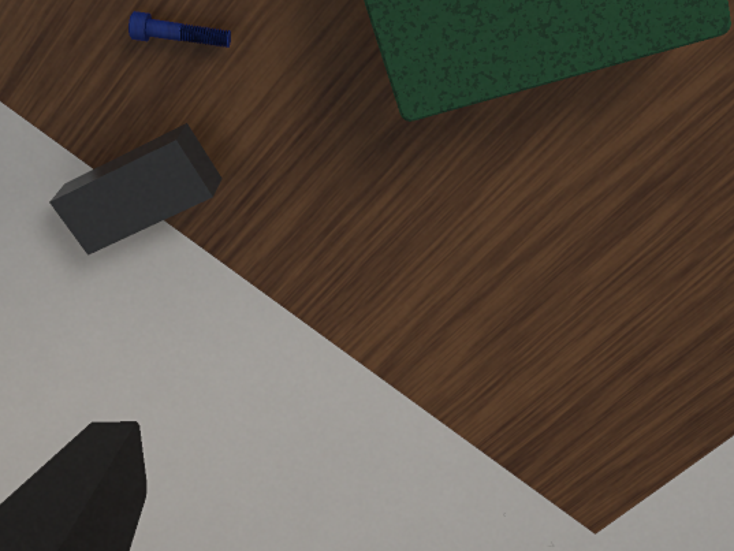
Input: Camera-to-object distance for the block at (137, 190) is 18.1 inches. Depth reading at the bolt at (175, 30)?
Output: Roughly 17 inches
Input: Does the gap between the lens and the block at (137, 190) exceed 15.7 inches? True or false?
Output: True
